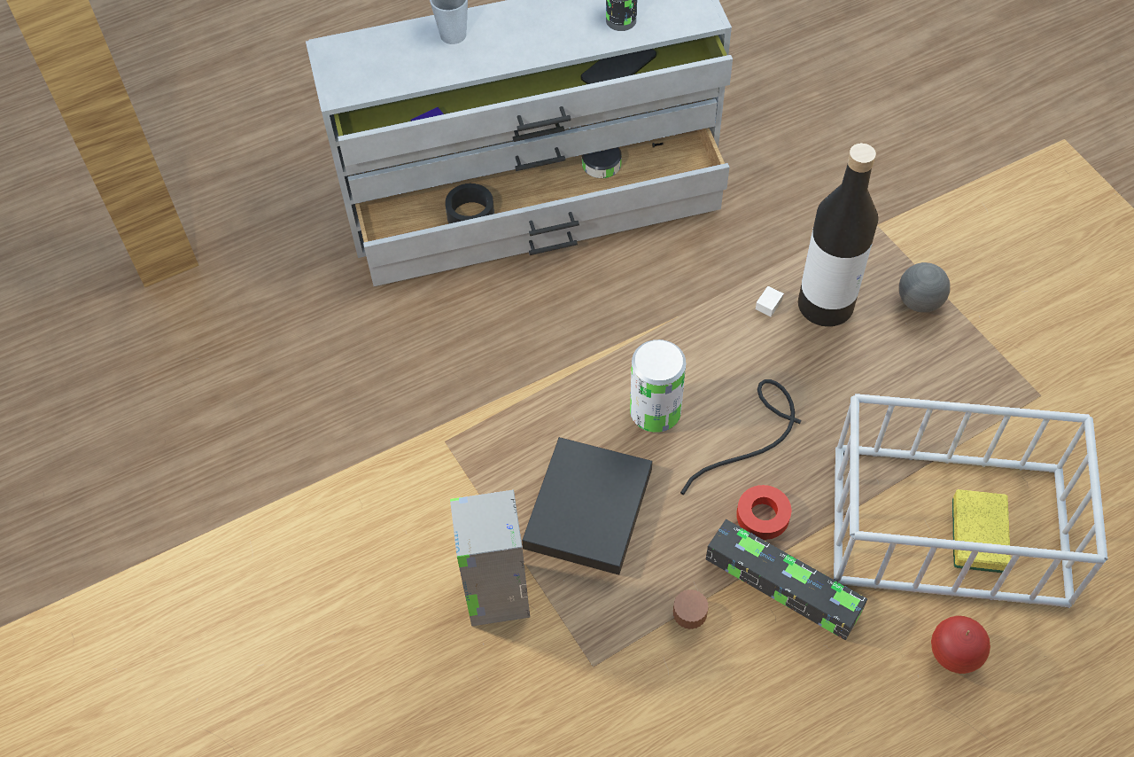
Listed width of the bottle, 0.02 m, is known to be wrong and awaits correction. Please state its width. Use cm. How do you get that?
Distance from the camera ~ 165.5 cm
Edges: (813, 227), (872, 242)
Span in pixels = sqrt((872 - 813)**2 + (242 - 227)**2) = 61 px
Focal length ~ 1340 px
Actual span = distance from the camera * span in pixels / focal length = 165.5 * 61 / 1340 = 7.5 cm
